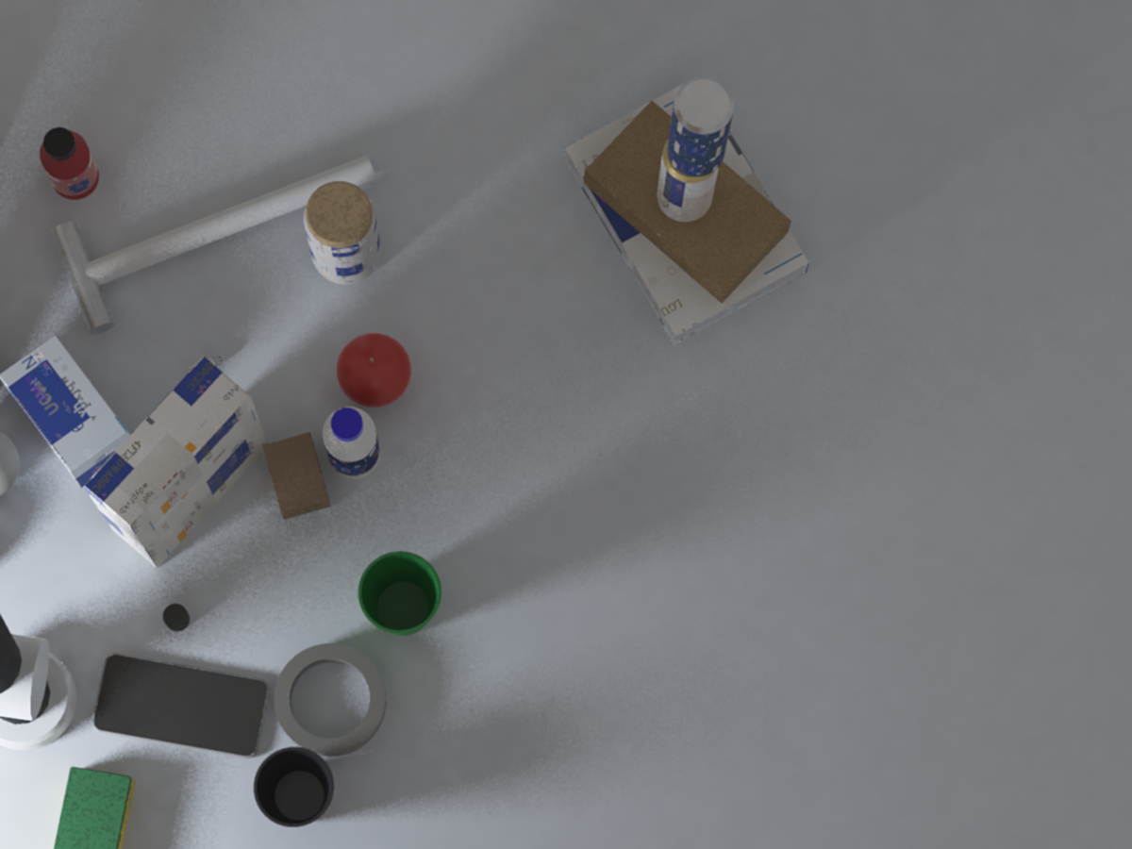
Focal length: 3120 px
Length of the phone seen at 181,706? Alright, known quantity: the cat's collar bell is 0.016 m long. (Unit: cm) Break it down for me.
Depth ≈ 295.8 cm
Opposite edges: (98, 691), (263, 720)
Size in the image = √((263 − 98)² + (720 − 691)²) = 168 px
True size = depth × size in the image ÷ focal length = 295.8 × 168 ÷ 3120 = 15.9 cm
